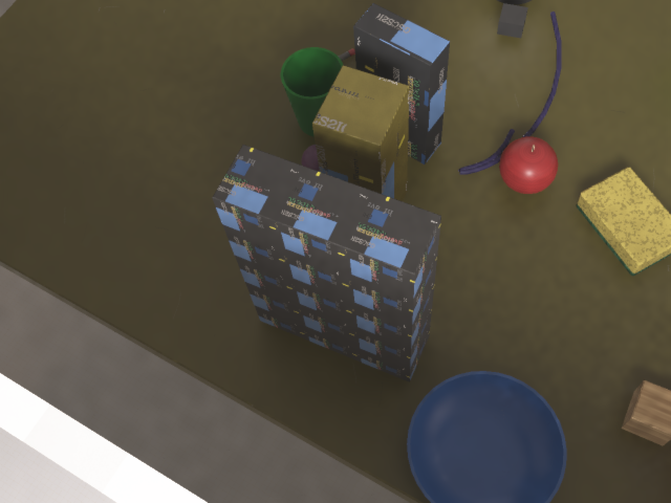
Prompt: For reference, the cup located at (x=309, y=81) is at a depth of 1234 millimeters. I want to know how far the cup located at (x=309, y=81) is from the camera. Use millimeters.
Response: 1234 millimeters

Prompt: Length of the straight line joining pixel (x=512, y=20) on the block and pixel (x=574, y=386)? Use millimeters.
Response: 564 millimeters

